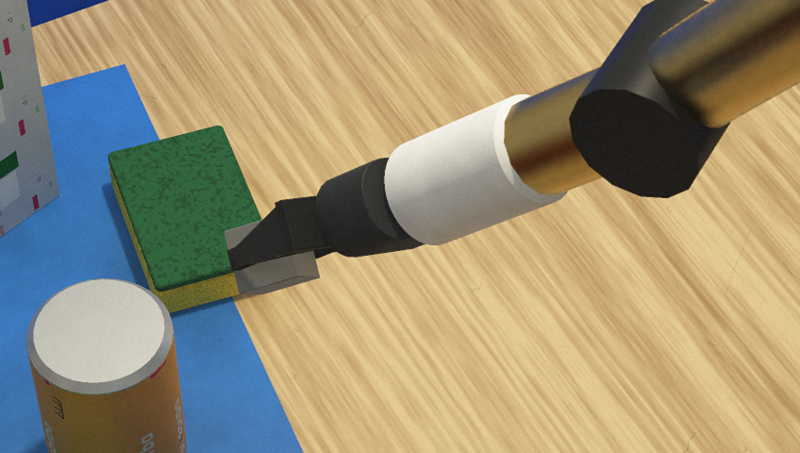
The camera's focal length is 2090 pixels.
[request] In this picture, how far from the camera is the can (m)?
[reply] ~1.04 m
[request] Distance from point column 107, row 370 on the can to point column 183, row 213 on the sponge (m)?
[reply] ~0.195 m
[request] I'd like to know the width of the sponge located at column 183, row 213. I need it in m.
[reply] ~0.074 m
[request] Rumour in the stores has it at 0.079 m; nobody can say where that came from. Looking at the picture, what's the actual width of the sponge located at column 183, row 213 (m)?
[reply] ~0.074 m
